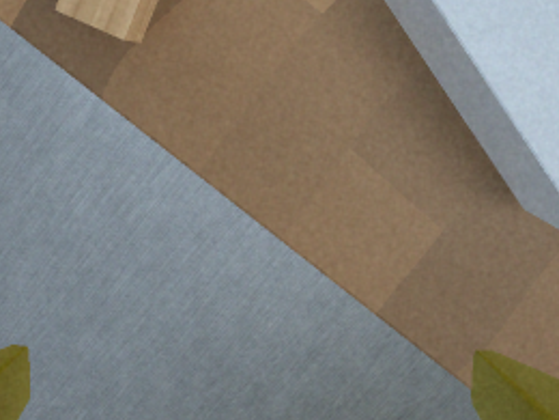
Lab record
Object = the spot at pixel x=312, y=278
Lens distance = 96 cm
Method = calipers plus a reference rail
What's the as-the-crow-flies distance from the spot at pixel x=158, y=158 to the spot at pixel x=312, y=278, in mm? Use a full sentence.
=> As the crow flies, the spot at pixel x=158, y=158 to the spot at pixel x=312, y=278 is 295 mm.
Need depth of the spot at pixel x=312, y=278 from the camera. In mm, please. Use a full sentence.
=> The distance between the lens and the spot at pixel x=312, y=278 is 960 mm.
